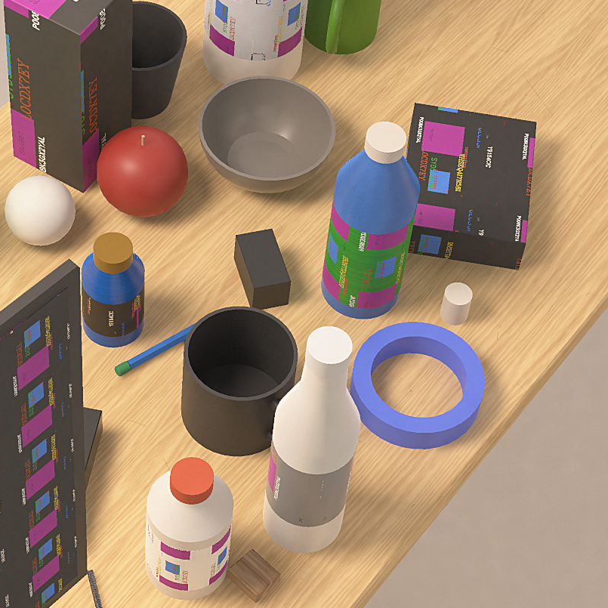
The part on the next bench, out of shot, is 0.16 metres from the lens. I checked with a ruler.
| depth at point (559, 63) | 1.8 metres. |
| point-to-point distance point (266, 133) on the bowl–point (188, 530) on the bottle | 0.5 metres. |
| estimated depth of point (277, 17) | 1.6 metres. |
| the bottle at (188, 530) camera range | 1.3 metres. |
